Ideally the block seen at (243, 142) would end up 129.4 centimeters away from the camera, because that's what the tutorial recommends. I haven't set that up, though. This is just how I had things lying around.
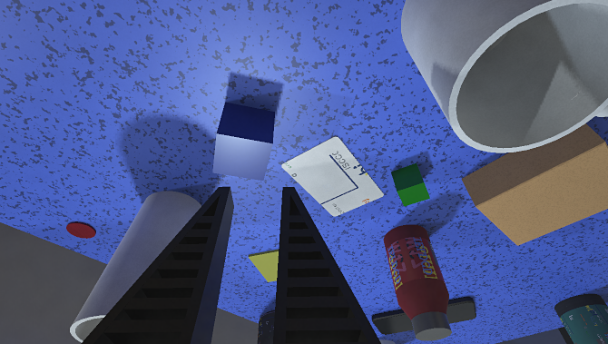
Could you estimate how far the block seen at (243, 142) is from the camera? 20.7 centimeters.
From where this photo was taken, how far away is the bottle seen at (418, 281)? 29.2 centimeters.
